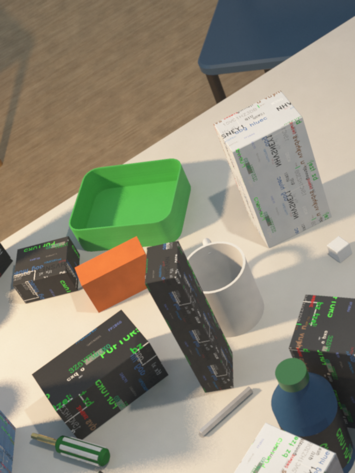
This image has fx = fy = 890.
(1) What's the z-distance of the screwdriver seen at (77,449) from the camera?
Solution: roughly 40.6 inches
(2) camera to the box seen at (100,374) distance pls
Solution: roughly 40.6 inches
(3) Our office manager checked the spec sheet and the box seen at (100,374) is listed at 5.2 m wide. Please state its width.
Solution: That 5.2 m doesn't fit this picture. I'd estimate 5.2 inches.
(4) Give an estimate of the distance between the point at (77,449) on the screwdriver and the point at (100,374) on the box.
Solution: roughly 3.6 inches
